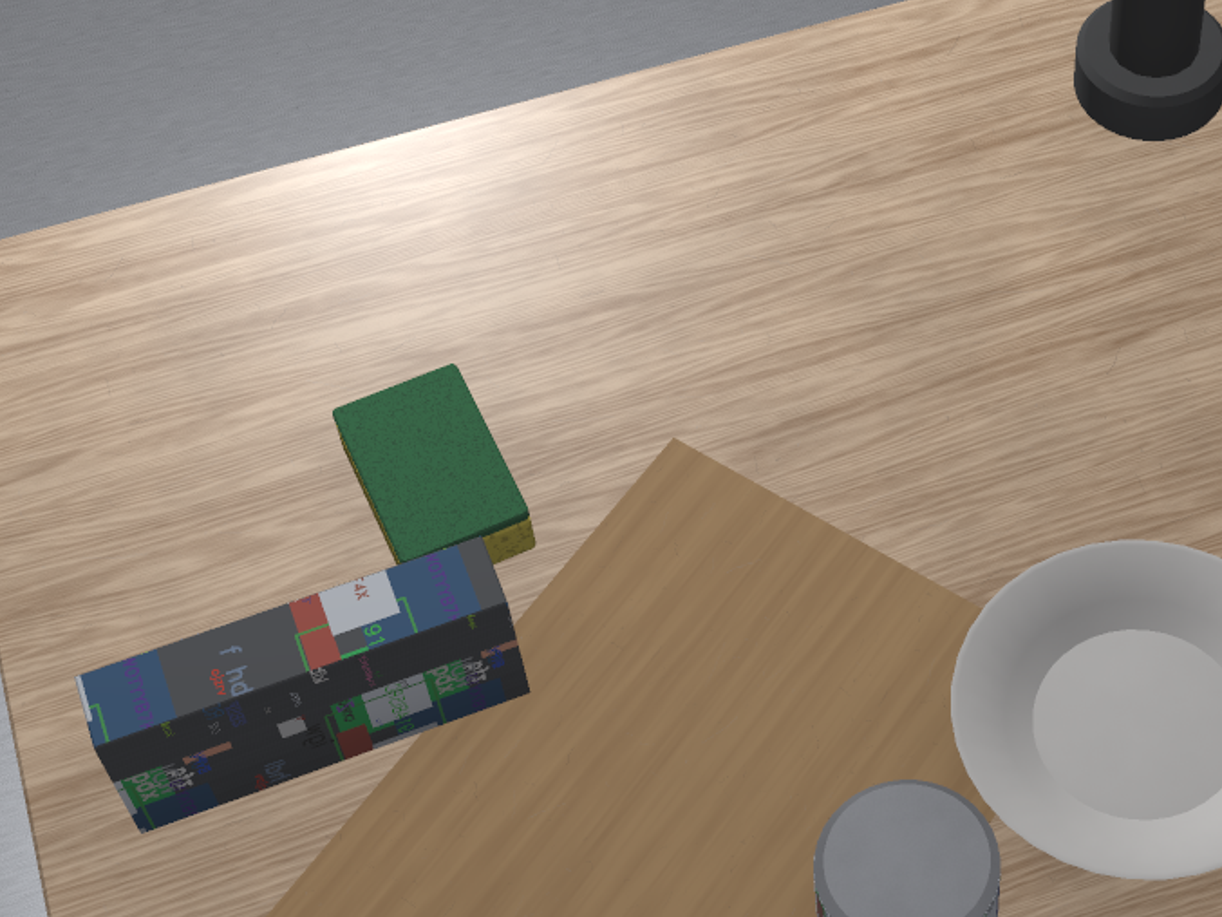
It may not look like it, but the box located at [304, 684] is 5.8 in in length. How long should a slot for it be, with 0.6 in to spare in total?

6.4 in

